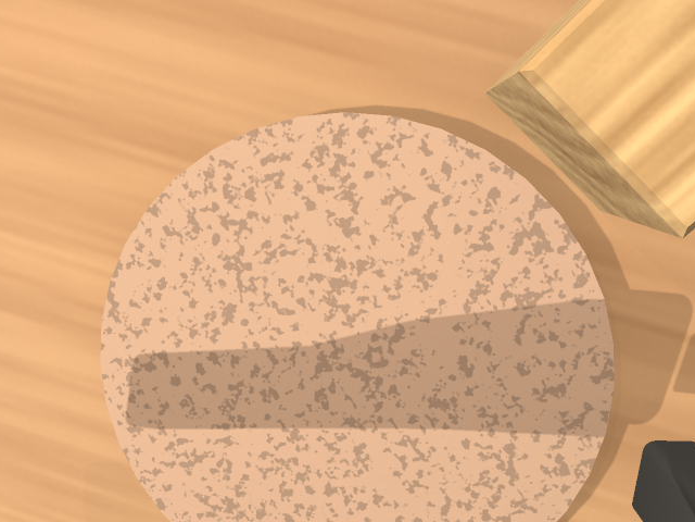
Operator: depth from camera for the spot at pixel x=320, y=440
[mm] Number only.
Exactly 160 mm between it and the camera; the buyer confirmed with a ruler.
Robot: 160
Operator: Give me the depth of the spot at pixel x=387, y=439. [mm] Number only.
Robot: 158
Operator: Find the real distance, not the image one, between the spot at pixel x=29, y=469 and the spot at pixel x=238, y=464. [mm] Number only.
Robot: 61
